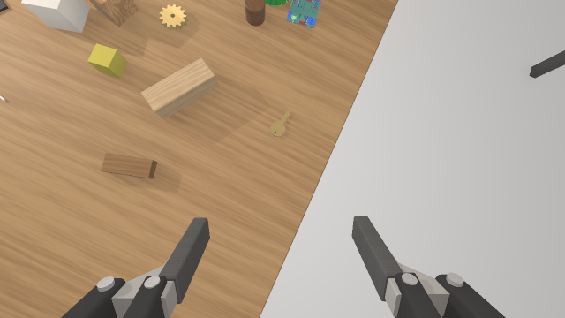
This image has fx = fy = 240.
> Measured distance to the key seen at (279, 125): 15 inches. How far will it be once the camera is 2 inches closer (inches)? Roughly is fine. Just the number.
13
